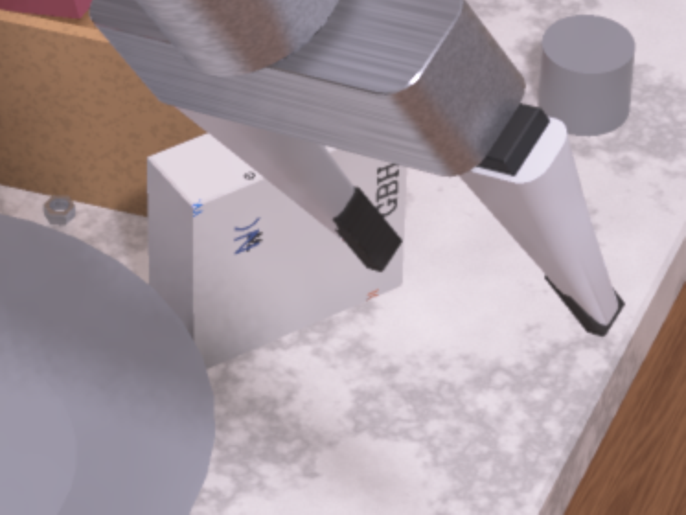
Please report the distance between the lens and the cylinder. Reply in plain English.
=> It's about 1.35 metres away.
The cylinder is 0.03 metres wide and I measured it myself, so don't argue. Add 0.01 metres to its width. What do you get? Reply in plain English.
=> That would be 0.04 metres.
